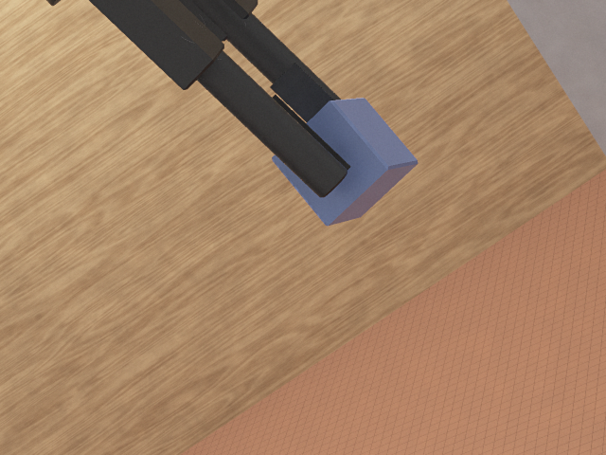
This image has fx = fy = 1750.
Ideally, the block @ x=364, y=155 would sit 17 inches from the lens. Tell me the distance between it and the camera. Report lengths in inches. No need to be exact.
Around 28 inches.
